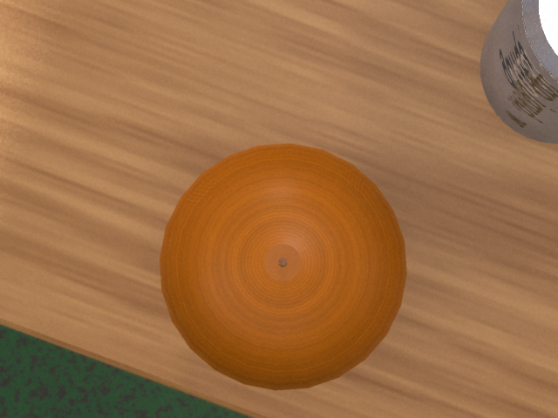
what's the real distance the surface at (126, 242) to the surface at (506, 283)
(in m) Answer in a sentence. Measured point to point, the surface at (126, 242) and the surface at (506, 283) are 0.132 m apart.
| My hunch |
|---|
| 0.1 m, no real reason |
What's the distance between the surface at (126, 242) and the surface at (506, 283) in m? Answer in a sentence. A straight line from the surface at (126, 242) to the surface at (506, 283) would be 0.132 m long.
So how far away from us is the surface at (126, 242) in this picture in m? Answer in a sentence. The camera is separated from the surface at (126, 242) by 0.684 m.
